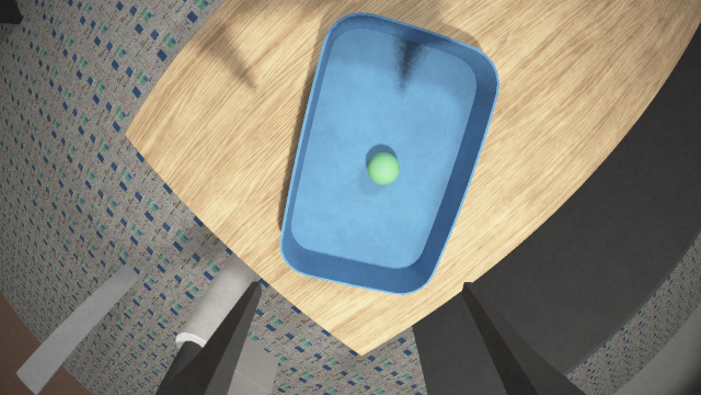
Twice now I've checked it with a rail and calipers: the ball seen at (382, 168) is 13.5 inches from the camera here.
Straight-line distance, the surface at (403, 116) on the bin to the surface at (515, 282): 22.2 inches.
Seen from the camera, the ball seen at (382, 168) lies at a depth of 13.5 inches.
